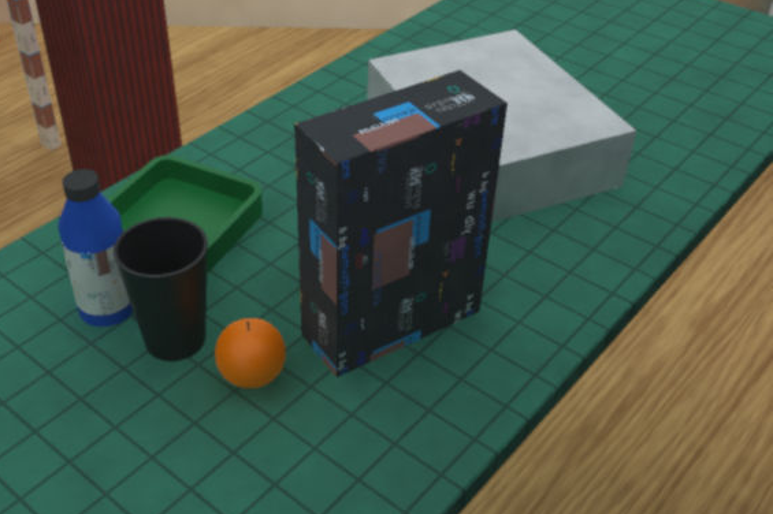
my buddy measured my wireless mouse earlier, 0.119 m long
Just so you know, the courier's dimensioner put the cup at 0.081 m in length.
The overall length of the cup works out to 0.081 m.
